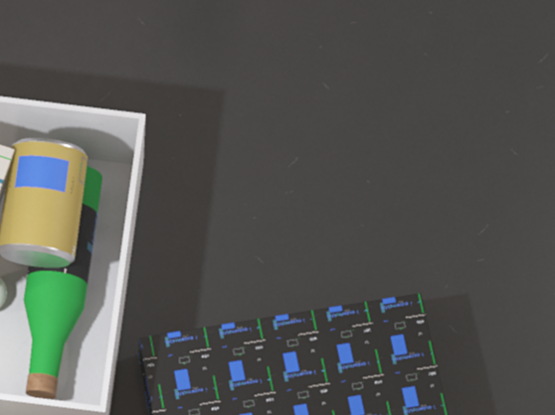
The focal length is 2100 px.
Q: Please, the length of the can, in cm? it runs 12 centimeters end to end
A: 12 centimeters
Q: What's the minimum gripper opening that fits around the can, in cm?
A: 7 centimeters
